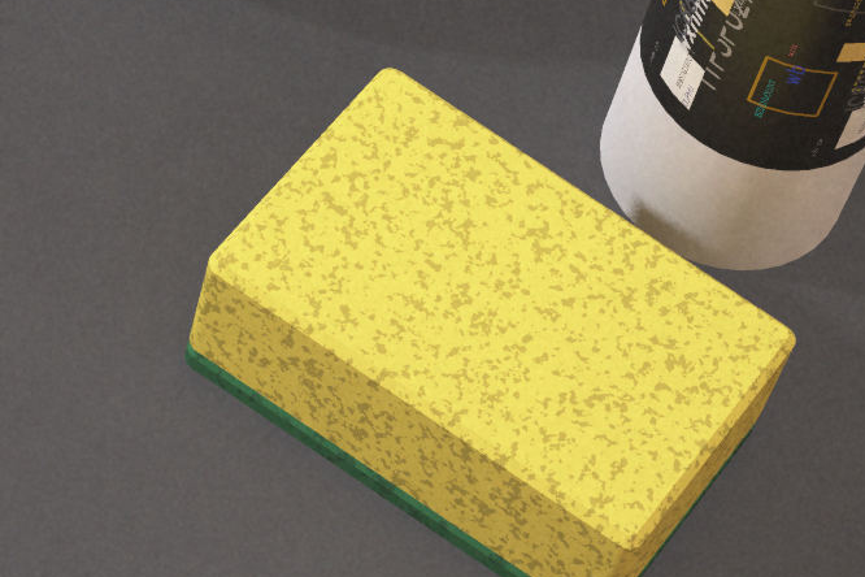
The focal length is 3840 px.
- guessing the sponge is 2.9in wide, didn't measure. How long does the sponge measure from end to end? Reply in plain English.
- My estimate is 4.5in.
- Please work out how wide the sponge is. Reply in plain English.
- Approximately 3.2in.
